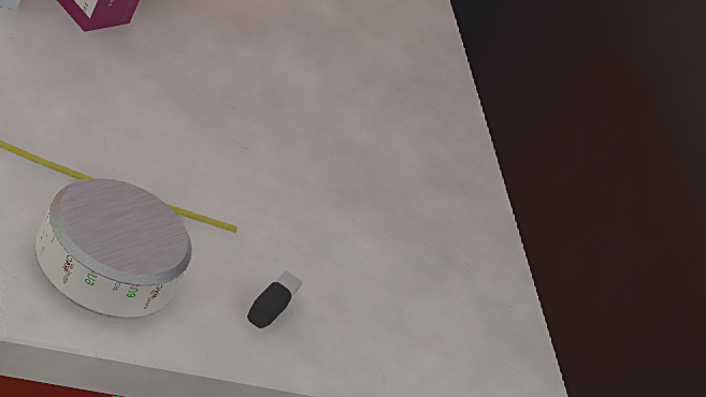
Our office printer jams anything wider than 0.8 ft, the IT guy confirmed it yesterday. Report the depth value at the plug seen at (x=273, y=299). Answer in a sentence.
It's about 4.4 ft away.
